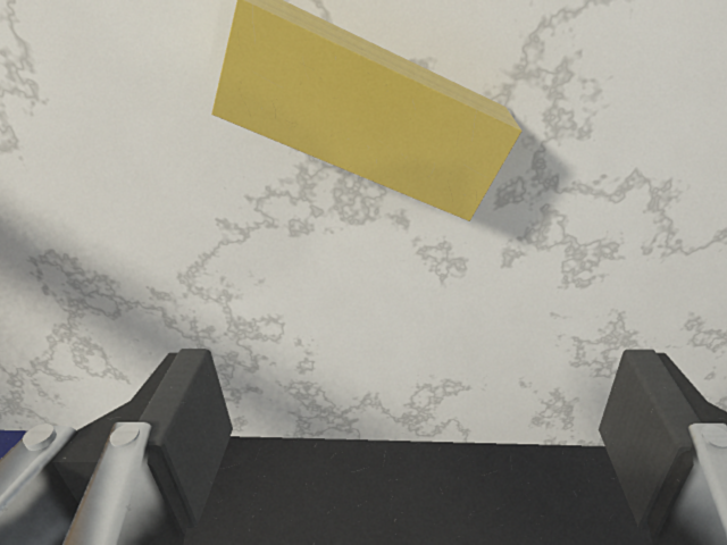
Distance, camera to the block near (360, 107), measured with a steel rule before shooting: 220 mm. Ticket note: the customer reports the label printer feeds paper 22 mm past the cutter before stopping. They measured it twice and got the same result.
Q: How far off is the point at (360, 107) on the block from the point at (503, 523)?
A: 560 mm
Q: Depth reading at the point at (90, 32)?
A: 257 mm
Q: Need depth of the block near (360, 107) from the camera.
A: 220 mm
